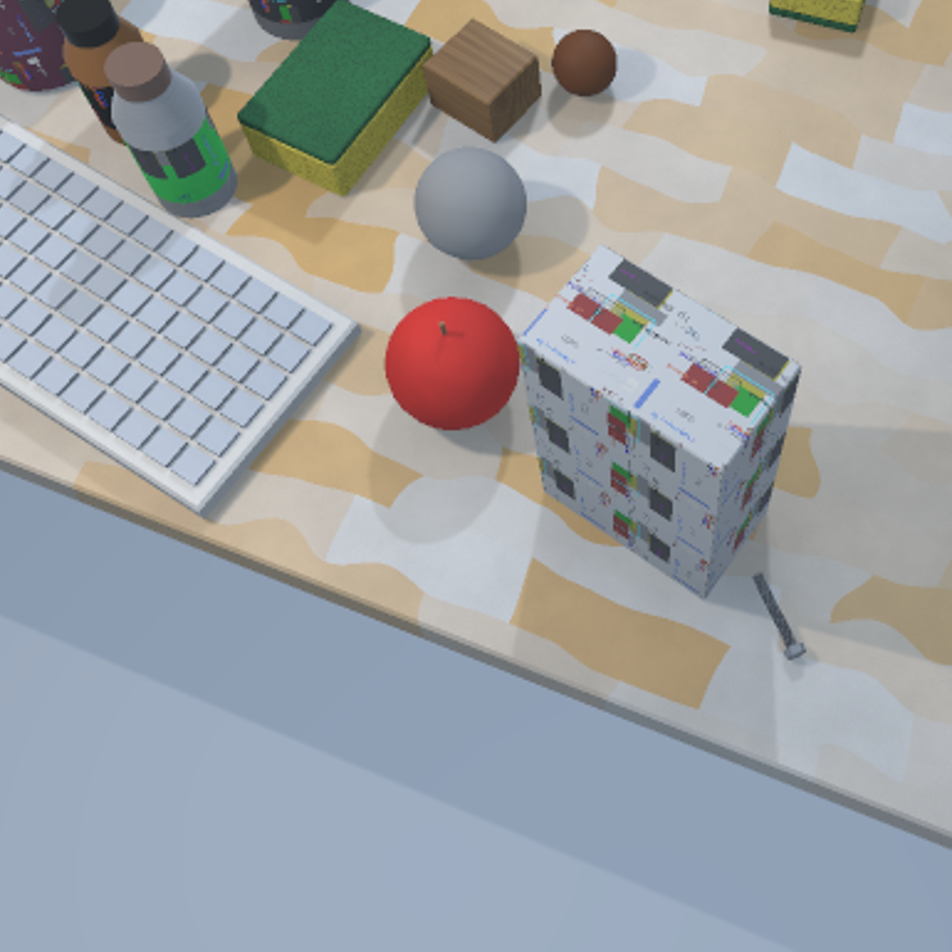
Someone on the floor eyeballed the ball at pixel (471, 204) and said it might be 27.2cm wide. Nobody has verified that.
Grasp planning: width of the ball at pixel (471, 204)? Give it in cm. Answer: 6
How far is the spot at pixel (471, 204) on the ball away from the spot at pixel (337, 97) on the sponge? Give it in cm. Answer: 12.4
